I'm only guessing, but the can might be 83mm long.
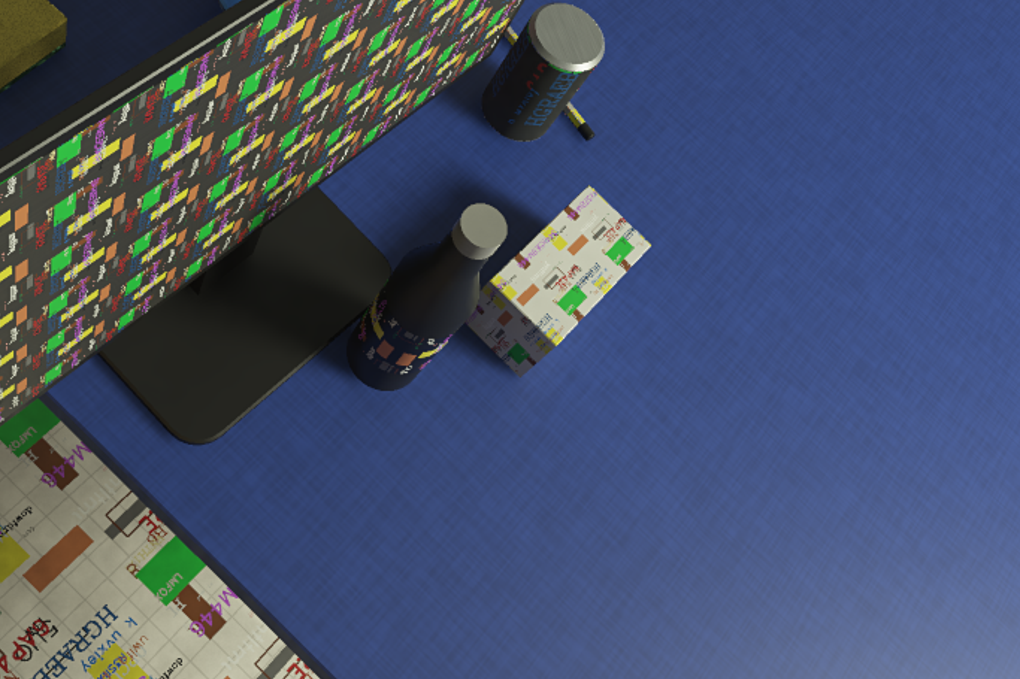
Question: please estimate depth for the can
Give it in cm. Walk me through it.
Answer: Real size ≈ 12.8 cm
Edge pixels: (502, 133), (583, 11)
Apparent size = √((583 − 502)² + (133 − 11)²) = 146 px
Focal length ≈ 1180 px
Distance = focal length × real size / apparent size = 1180 × 12.8 / 146 = 103.5 cm
